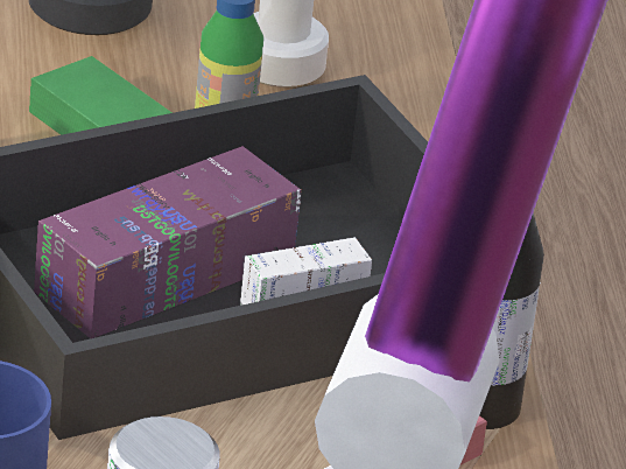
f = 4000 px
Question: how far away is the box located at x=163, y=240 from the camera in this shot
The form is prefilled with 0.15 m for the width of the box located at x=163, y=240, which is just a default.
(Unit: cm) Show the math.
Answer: Physical size ≈ 9.5 cm
Edges: (145, 182), (189, 300)
Apparent size = sqrt((189 - 145)^2 + (300 - 182)^2) = 126 px
Depth = focal length * physical size / apparent size = 4000 * 9.5 / 126 = 301.6 cm
